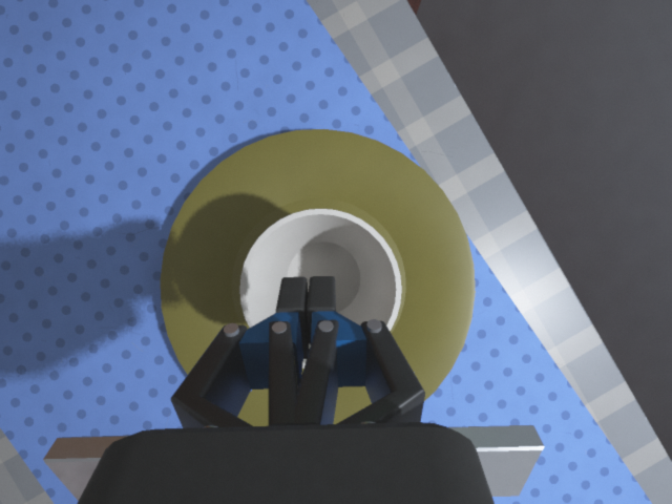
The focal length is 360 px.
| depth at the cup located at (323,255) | 276 millimeters |
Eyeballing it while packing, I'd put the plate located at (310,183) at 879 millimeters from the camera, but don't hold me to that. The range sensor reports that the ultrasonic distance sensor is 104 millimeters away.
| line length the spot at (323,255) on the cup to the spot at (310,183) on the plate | 56 millimeters |
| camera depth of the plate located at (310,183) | 275 millimeters |
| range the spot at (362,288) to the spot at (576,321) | 175 millimeters |
